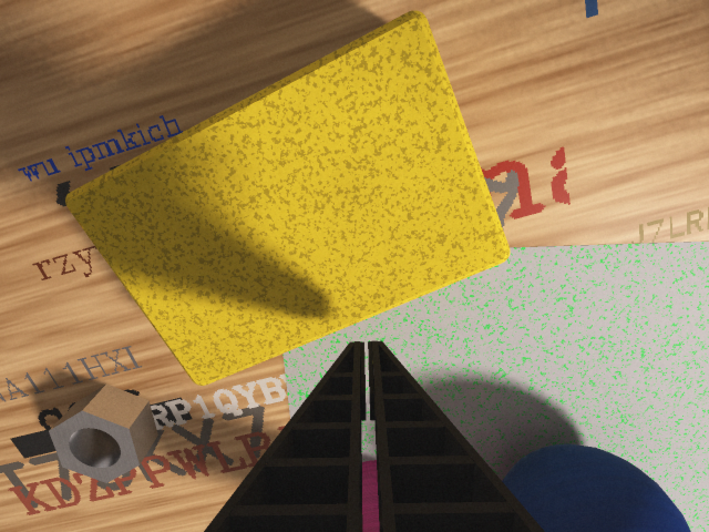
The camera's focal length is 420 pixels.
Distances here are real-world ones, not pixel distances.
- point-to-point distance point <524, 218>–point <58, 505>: 24.8 centimetres
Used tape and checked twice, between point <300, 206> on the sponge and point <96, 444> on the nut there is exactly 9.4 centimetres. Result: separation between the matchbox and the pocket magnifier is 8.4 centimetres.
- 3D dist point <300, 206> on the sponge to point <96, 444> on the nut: 9.4 centimetres
